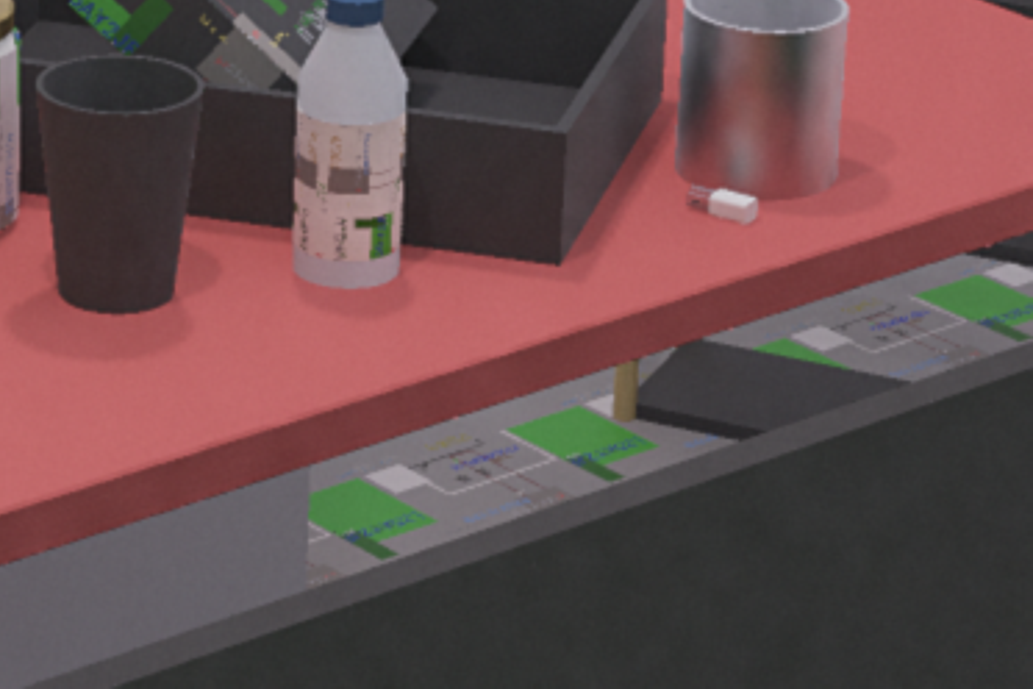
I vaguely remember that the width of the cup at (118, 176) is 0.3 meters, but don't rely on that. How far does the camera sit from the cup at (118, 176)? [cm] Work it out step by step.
Actual size ~ 7.0 cm
Edges: (48, 184), (187, 184)
Apparent size = 187 - 48 = 139 px
Focal length ~ 5030 px
Distance from the camera = focal length * actual size / apparent size = 5030 * 7.0 / 139 = 253.3 cm
